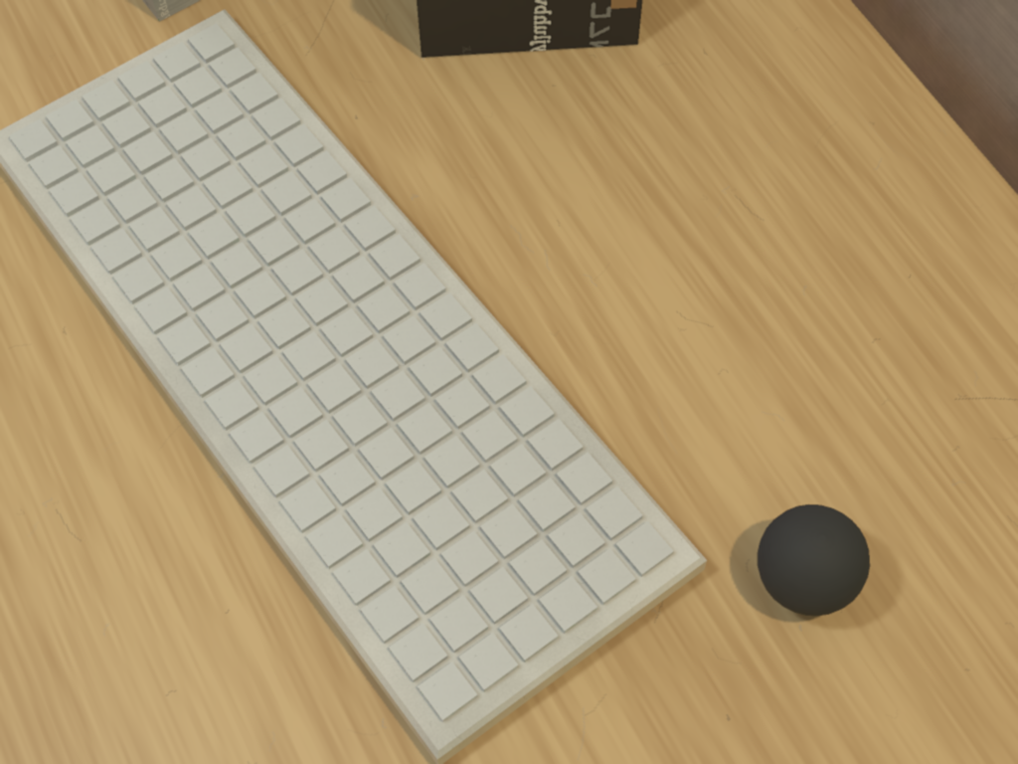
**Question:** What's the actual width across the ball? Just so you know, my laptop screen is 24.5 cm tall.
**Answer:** 4.2 cm.

